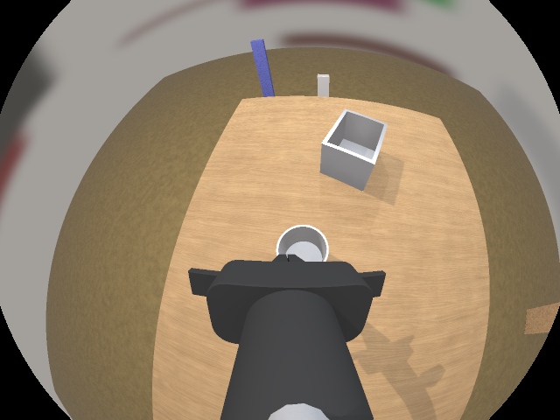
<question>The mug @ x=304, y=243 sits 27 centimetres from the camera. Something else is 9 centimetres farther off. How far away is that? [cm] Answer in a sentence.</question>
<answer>Going by the figure you gave, it's 36 centimetres.</answer>
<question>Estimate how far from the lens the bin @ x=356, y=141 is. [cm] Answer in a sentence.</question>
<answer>The distance from the camera to the bin @ x=356, y=141 is 34 centimetres.</answer>
